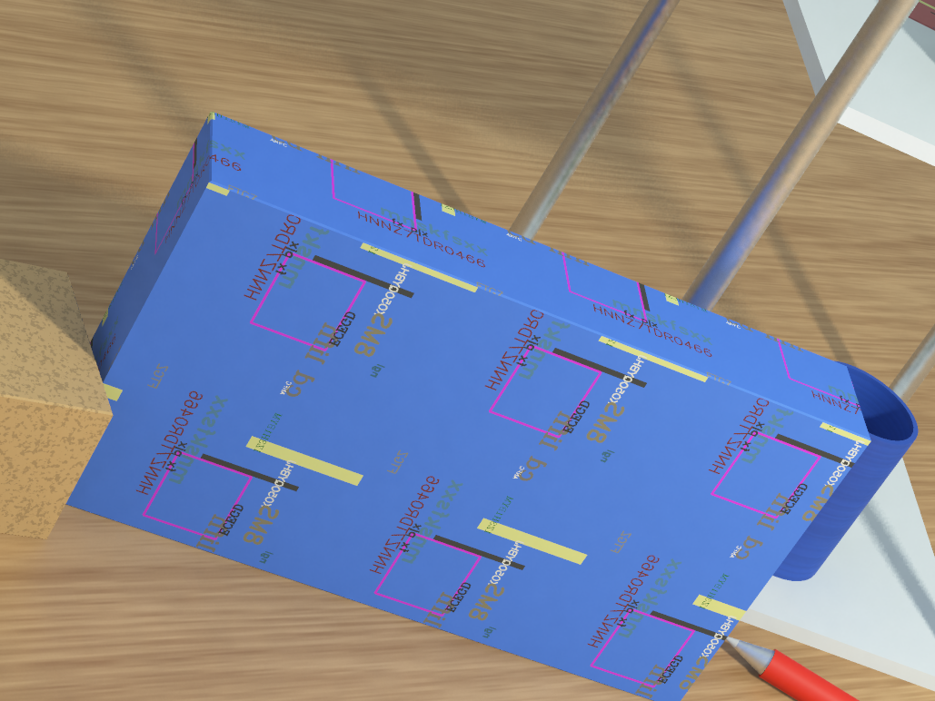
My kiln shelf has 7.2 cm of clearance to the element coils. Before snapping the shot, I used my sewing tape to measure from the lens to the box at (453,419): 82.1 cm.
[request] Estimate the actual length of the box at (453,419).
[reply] 24.2 cm.
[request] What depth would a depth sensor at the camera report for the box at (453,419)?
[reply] 82.1 cm.
